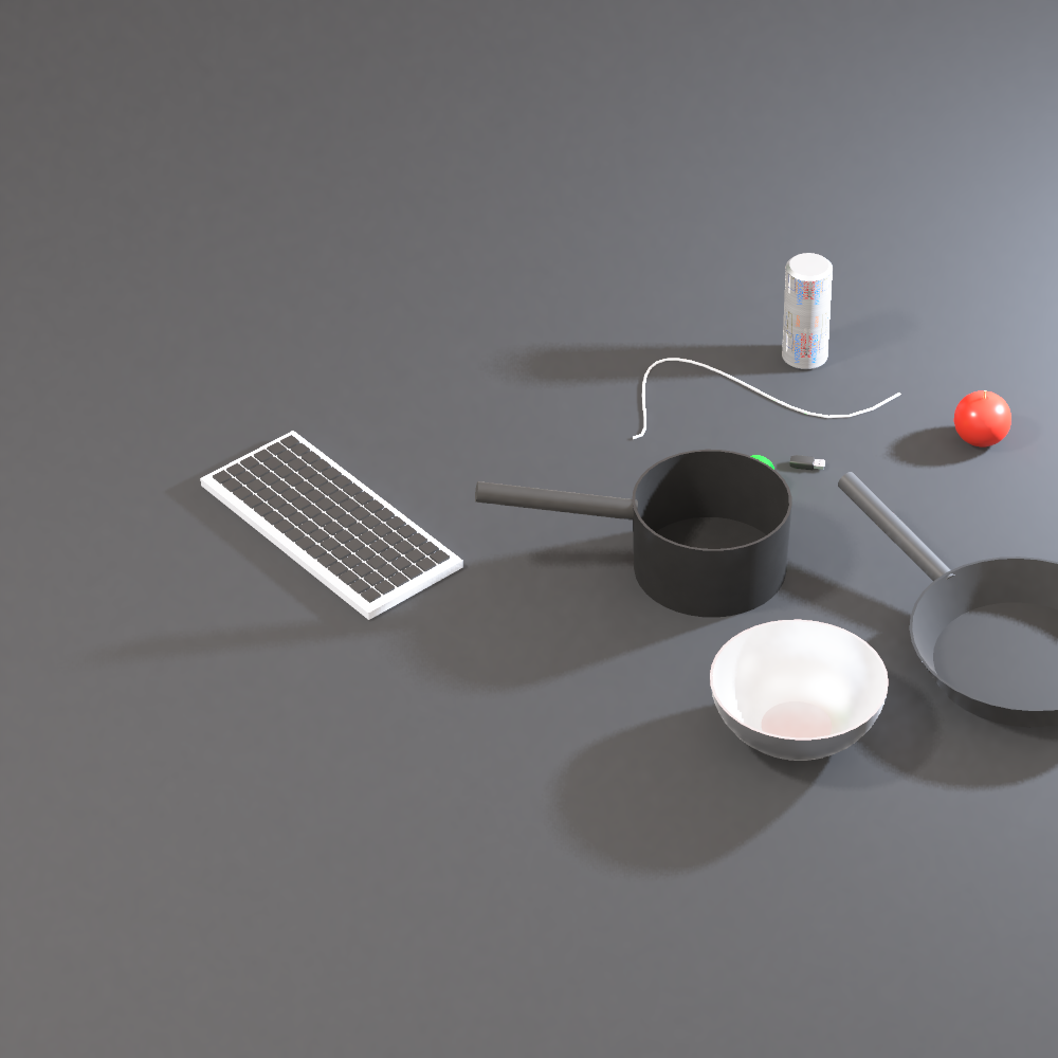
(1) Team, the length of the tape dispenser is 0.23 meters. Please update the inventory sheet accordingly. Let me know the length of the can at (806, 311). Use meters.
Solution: 0.14
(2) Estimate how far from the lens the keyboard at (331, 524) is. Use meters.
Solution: 3.71
